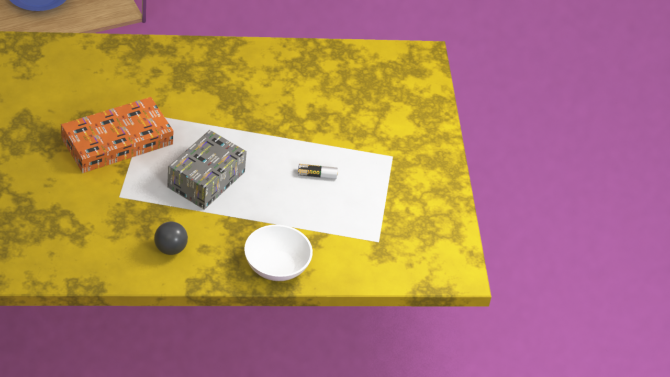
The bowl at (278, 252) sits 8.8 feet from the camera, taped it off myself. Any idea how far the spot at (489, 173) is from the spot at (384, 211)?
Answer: Approximately 3.4 feet.
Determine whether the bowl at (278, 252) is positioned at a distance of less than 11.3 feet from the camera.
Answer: Yes.
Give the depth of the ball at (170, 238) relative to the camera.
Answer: Approximately 8.6 feet.
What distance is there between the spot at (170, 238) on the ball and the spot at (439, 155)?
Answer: Approximately 1.7 feet.
